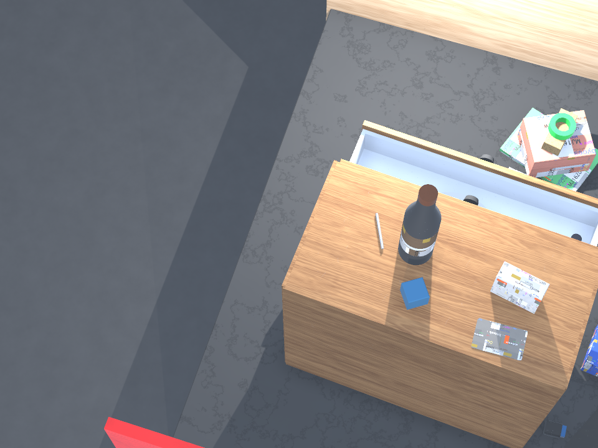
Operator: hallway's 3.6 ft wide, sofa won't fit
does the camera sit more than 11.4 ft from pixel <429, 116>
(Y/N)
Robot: N
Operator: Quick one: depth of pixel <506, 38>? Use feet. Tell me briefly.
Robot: I'd say 8.8 ft.
